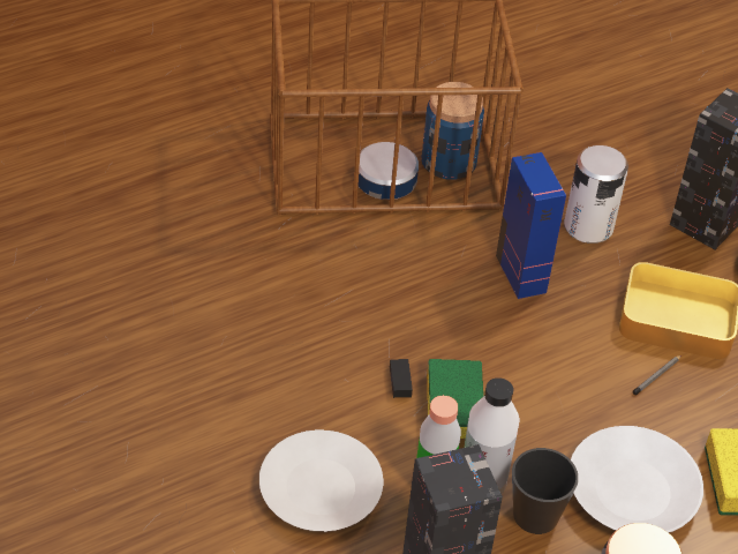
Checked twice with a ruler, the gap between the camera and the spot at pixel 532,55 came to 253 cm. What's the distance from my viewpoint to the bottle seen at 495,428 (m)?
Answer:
1.85 meters
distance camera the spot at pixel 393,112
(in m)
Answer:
2.4 meters
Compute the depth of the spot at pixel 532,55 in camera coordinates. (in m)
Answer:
2.53 meters
